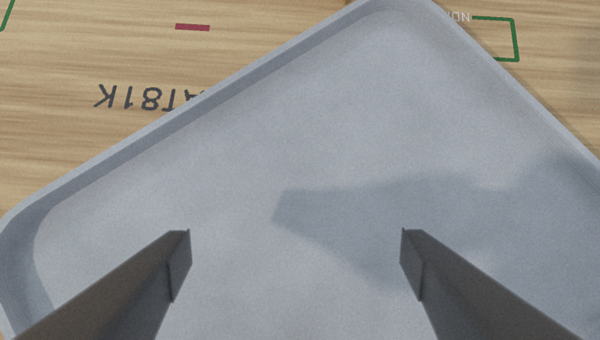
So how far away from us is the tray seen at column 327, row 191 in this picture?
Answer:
Roughly 167 mm from the viewpoint.
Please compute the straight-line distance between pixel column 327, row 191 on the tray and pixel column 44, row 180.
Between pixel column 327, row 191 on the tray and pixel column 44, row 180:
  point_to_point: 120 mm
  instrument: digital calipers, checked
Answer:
The stated value is 120 mm.
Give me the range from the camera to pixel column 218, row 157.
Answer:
173 mm.
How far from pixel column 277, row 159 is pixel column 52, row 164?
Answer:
I get 97 mm.
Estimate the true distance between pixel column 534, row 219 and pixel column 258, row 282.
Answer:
Straight line: 114 mm.
